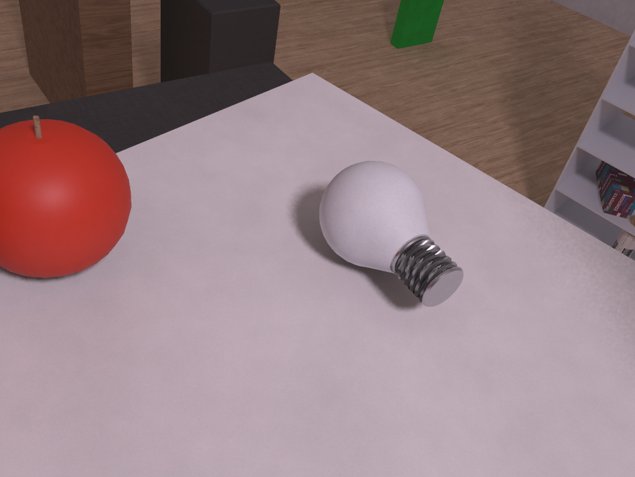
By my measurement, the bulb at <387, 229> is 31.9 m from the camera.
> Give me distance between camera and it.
I think there's been a mix-up: it looks like 31.9 centimetres, not 31.9 m.
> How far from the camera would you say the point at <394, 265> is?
It's about 32.3 centimetres away.
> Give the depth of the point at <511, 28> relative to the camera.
Somewhere near 305.8 centimetres.
